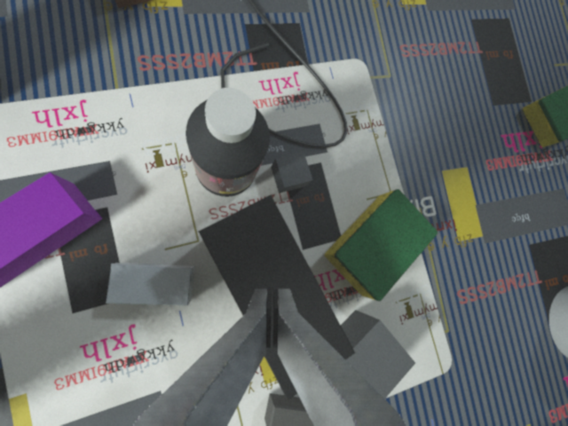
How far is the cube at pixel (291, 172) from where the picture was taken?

0.288m

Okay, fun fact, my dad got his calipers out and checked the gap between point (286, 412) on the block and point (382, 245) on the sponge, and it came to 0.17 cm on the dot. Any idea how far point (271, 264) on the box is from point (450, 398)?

0.275m

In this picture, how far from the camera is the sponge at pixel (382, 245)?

0.291m

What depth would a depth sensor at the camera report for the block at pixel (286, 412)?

0.263m

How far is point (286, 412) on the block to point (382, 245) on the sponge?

That 0.17 cm doesn't fit this picture. I'd estimate 0.17m.

